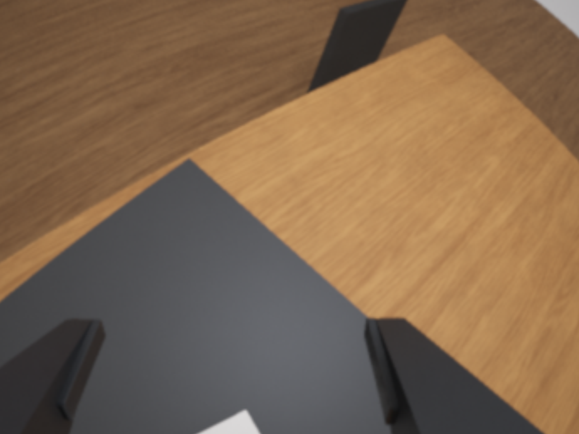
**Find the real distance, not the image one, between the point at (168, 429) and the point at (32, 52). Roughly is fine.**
Close to 190 centimetres.

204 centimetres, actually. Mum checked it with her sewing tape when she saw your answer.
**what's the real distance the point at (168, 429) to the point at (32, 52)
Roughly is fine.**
Based on your figure, 204 centimetres.

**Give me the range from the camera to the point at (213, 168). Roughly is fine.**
That's 49 centimetres.

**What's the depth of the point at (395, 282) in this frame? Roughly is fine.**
That's 48 centimetres.

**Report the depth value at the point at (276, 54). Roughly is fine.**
The camera is 213 centimetres from the point at (276, 54).

